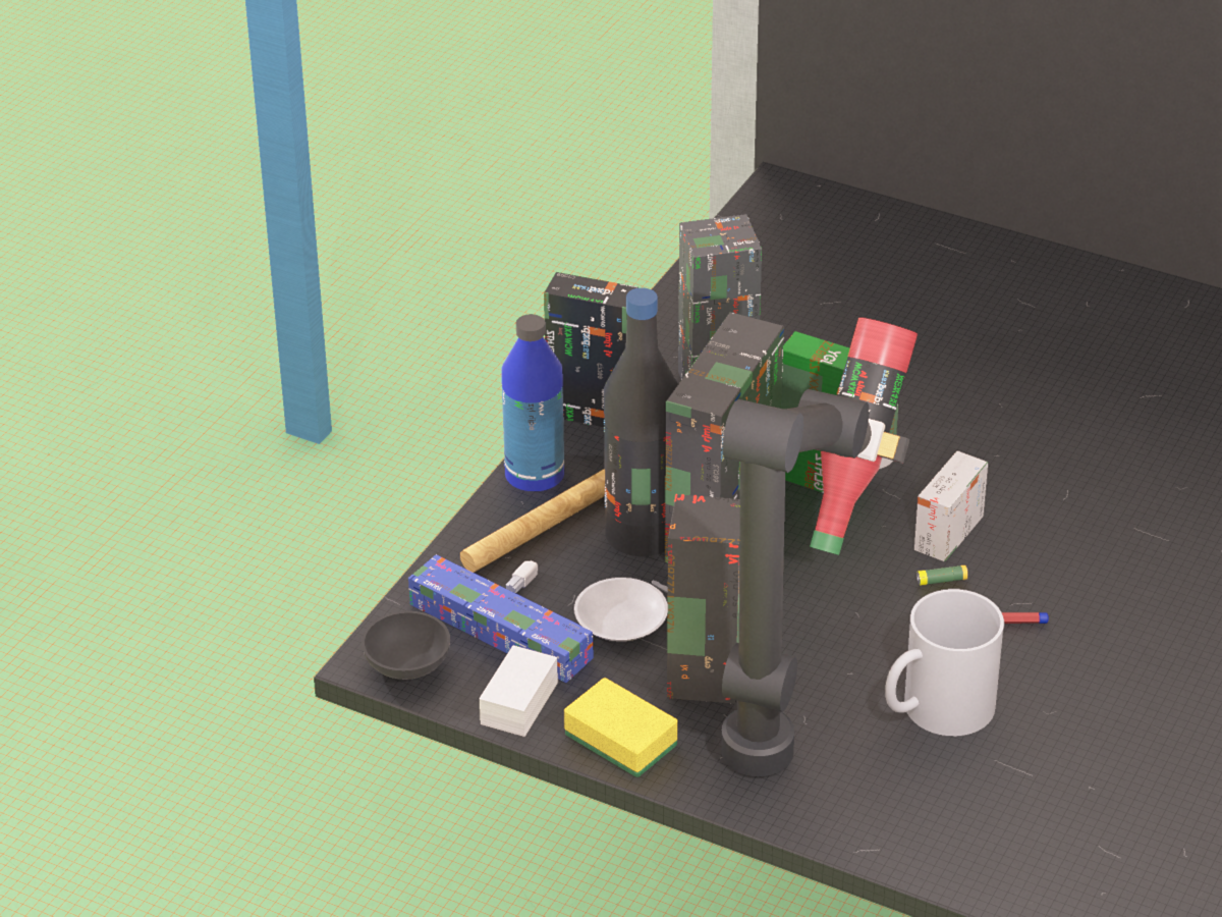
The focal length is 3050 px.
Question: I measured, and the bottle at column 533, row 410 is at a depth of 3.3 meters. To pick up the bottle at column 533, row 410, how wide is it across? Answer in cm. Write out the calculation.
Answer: Depth = 330.0 cm (your figure)
Opposite edges: (502, 403), (562, 401)
Size in pixels = √((562 - 502)² + (403 - 401)²) = 60 px
Actual size = depth · size in pixels / focal length = 330.0 · 60 / 3050 = 6.5 cm
